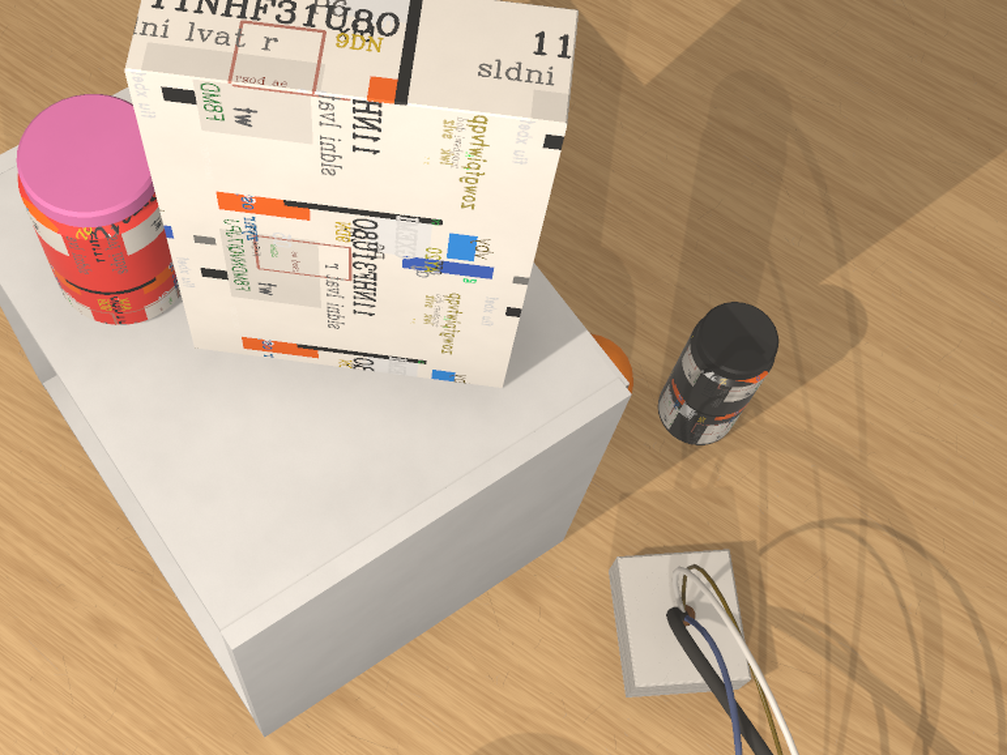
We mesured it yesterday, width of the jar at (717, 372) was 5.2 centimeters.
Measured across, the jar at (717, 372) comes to 5.2 centimeters.
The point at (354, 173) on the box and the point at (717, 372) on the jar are 41.3 centimeters apart.
